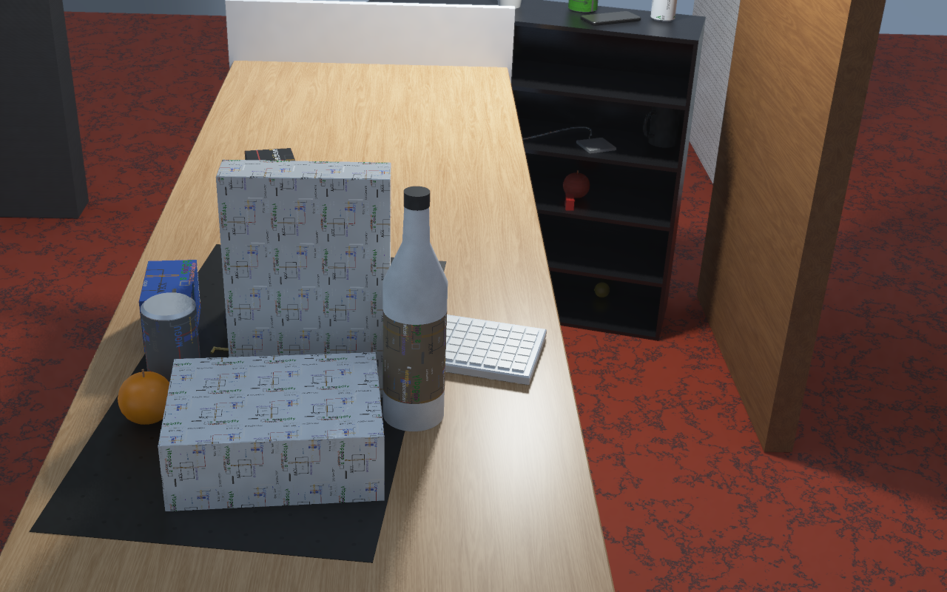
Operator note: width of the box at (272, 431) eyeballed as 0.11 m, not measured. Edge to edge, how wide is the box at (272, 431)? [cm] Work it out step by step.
Distance ≈ 125.5 cm
Opposite edges: (160, 435), (382, 425)
Size in pixels = √((382 − 160)² + (435 − 425)²) = 222 px
Focal length ≈ 1160 px
Physical size = distance × size in pixels ÷ focal length = 125.5 × 222 ÷ 1160 = 24.0 cm
